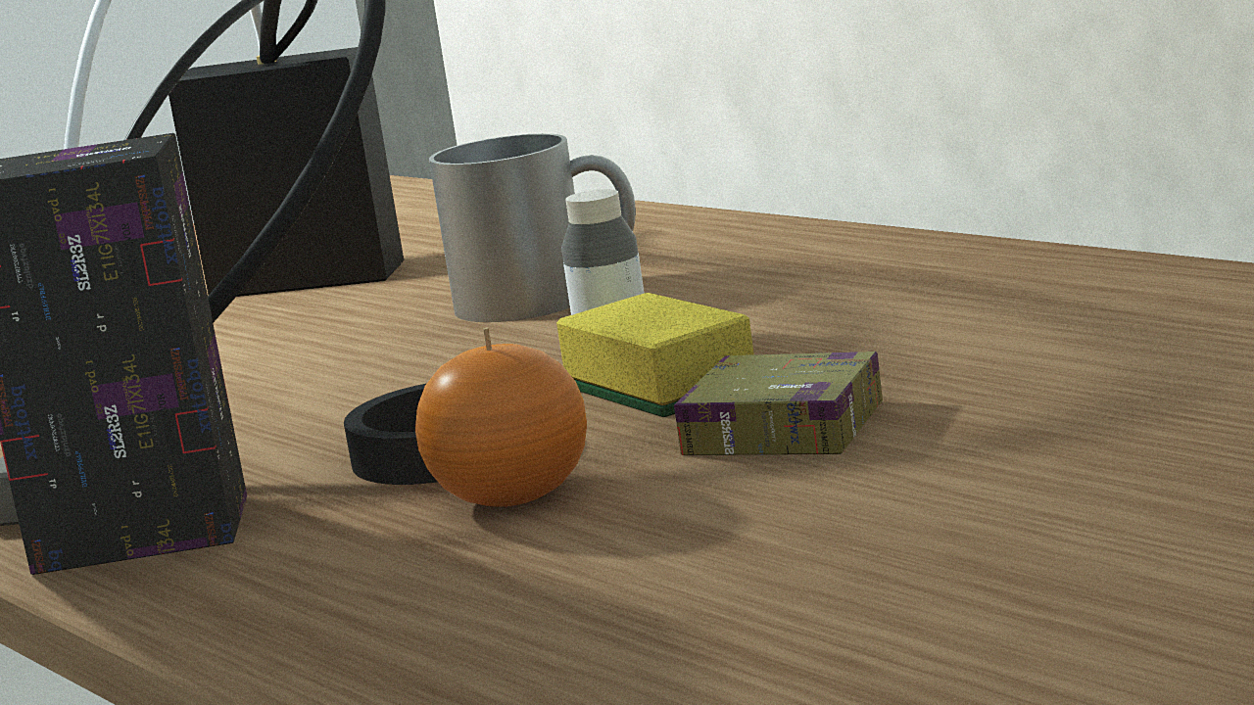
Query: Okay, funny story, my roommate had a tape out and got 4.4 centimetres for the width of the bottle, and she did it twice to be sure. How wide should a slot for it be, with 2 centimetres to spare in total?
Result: 6.4 centimetres
